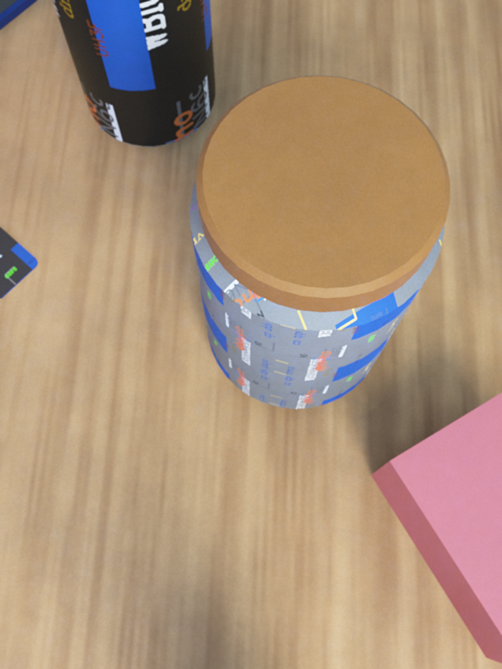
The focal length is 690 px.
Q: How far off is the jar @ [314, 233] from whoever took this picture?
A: 7.5 inches
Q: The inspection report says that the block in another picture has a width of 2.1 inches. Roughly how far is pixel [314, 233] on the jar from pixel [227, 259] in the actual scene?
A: 1 inch
